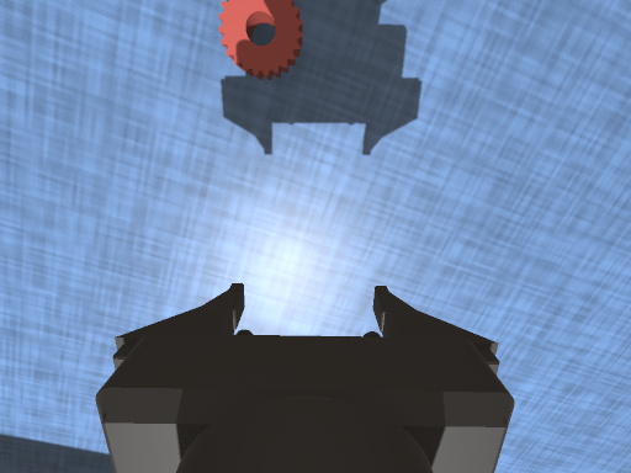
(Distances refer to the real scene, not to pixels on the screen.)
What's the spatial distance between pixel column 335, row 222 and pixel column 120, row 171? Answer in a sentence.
The 3D distance between pixel column 335, row 222 and pixel column 120, row 171 comes to 148 mm.
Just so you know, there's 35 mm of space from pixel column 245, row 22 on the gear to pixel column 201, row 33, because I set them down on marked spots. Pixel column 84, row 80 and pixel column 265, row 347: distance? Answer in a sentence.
Between pixel column 84, row 80 and pixel column 265, row 347, the distance is 200 mm.
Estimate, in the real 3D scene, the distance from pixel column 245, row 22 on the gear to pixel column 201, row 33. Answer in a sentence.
Taking depth into account, pixel column 245, row 22 on the gear and pixel column 201, row 33 are 35 mm apart.
